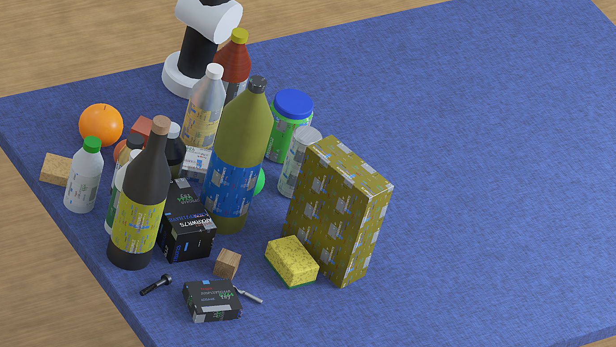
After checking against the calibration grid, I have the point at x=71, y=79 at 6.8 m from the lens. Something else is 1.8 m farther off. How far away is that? 8.6 m
